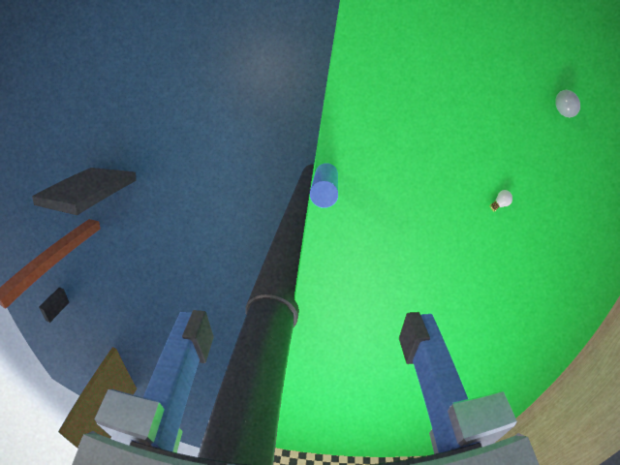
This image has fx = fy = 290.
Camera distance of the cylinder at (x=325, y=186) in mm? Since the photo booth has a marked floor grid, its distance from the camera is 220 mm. 220 mm.
